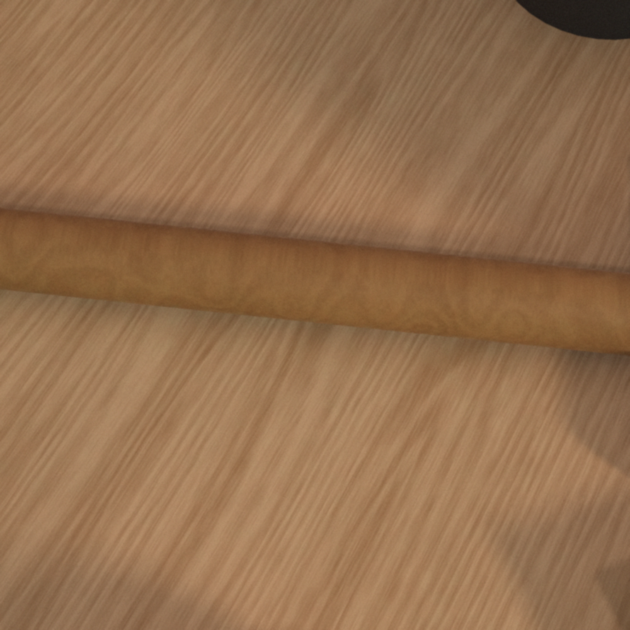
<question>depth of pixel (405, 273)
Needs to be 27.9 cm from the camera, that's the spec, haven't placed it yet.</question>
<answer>That's 36.1 cm.</answer>
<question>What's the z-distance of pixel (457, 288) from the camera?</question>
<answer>The depth is 36 cm.</answer>
